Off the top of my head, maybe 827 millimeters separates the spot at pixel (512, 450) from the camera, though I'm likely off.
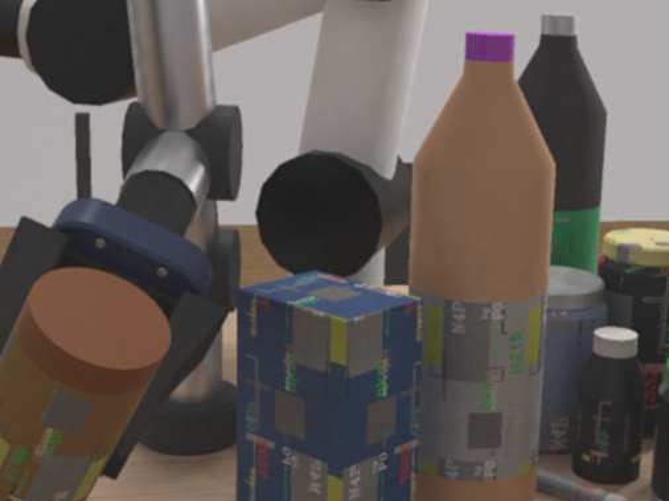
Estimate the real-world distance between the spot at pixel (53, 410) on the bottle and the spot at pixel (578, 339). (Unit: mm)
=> Approximately 474 millimeters
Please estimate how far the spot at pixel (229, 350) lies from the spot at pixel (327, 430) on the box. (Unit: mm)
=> Approximately 458 millimeters
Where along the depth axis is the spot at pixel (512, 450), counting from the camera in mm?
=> Approximately 774 millimeters
